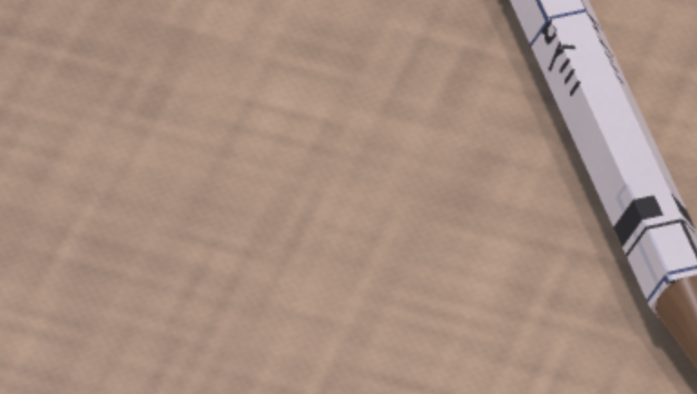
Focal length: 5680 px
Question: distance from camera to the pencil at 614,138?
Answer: Roughly 67 cm.

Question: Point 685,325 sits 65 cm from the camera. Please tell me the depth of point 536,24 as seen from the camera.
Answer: Roughly 68.4 cm.

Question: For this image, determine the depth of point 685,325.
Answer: 65 cm.

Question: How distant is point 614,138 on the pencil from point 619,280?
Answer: Roughly 1.7 cm.

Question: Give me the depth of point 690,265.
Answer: Roughly 65.4 cm.

